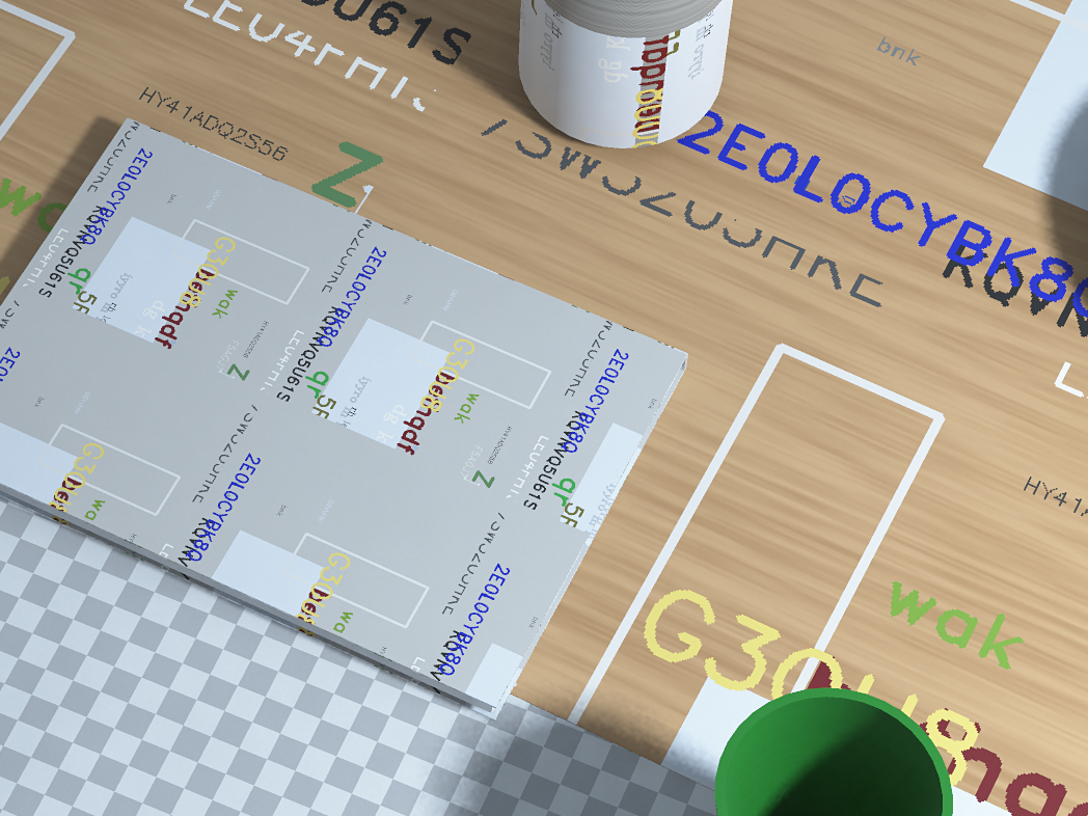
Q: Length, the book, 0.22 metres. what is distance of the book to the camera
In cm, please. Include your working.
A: Actual size ≈ 22.0 cm (as stated)
Endpoints: (20, 278), (593, 538)
Apparent size = sqrt((593 - 20)^2 + (538 - 278)^2) = 629 px
Focal length ≈ 3340 px
Depth = focal length * actual size / apparent size = 3340 * 22.0 / 629 = 116.8 cm
